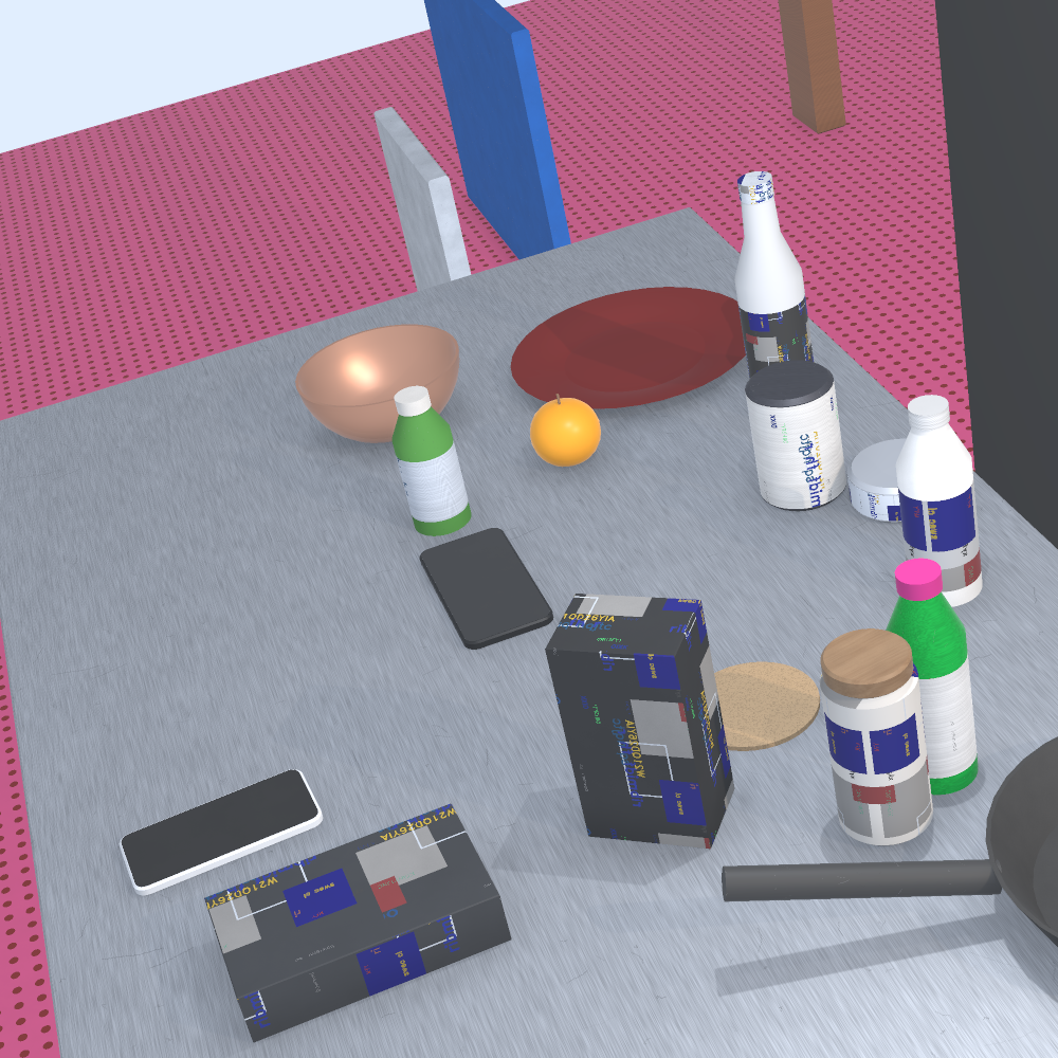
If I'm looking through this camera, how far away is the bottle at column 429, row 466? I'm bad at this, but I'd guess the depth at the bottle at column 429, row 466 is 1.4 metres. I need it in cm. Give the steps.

Actual size ≈ 5.1 cm
Endpoints: (399, 467), (456, 453)
Apparent size = √((456 - 399)² + (467 - 453)²) = 59 px
Focal length ≈ 2000 px
Distance = focal length × actual size / apparent size = 2000 × 5.1 / 59 = 172.9 cm
